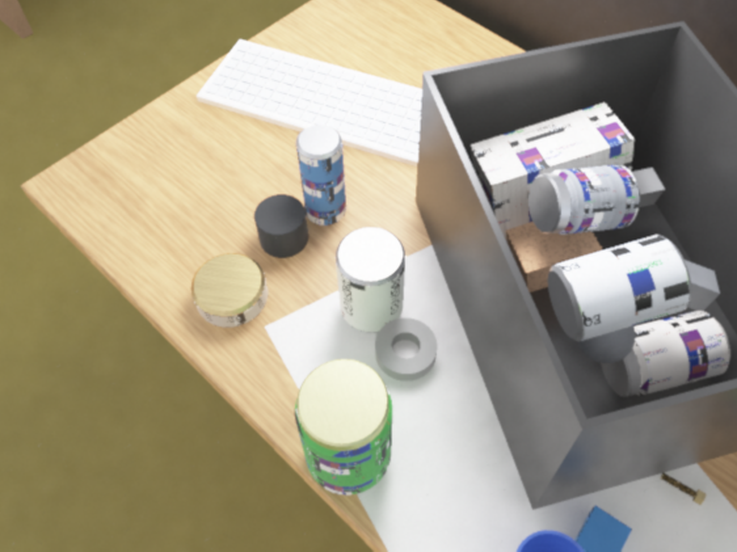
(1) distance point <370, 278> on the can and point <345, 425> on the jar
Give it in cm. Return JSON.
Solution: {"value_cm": 17}
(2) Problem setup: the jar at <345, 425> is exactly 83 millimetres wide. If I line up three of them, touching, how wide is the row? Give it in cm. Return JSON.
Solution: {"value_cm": 24.9}
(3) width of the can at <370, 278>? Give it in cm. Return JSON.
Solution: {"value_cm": 6.8}
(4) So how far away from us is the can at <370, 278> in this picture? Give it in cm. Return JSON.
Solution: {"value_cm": 74.9}
